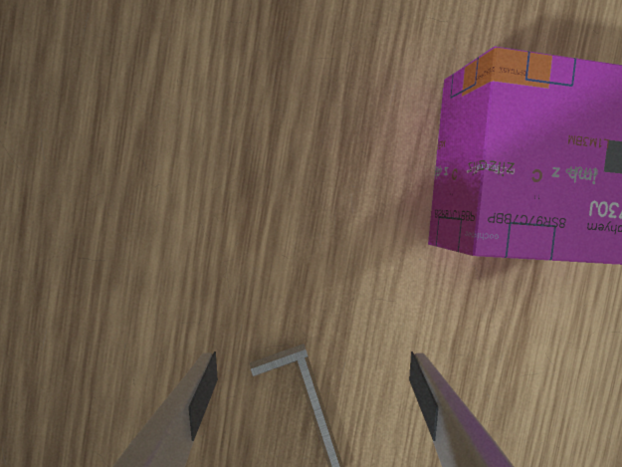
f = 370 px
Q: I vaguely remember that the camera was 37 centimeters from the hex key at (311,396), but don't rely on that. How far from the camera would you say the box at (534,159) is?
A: 16 centimeters
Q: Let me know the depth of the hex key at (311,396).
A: 20 centimeters
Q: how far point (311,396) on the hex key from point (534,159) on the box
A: 16 centimeters
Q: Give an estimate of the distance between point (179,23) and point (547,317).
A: 25 centimeters
